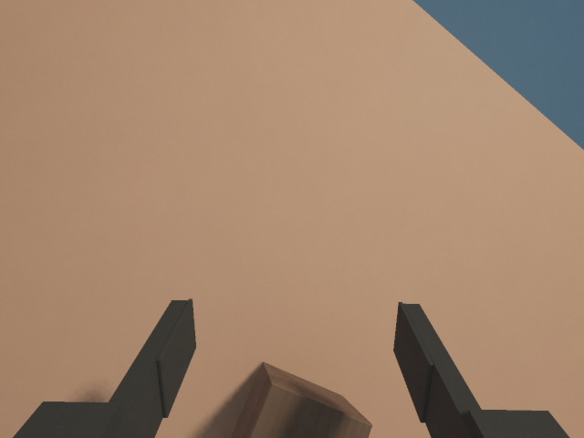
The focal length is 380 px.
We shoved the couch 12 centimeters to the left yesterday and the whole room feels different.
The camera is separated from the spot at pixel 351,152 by 17.8 centimeters.
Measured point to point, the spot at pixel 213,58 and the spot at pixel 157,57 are 2.5 centimeters apart.
